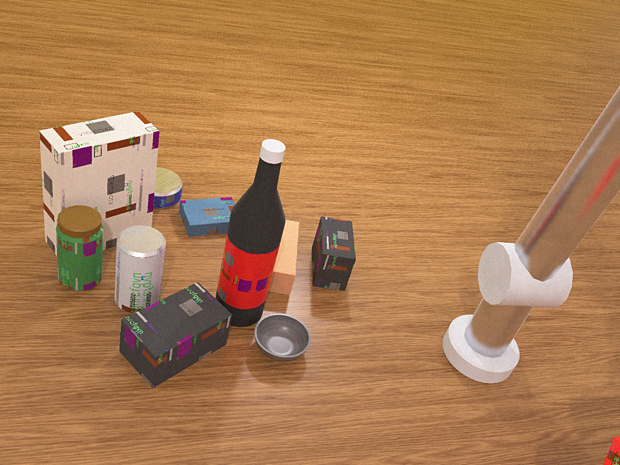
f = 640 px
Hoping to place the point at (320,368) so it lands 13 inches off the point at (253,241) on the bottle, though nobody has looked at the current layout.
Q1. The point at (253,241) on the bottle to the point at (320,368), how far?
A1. 8.8 inches

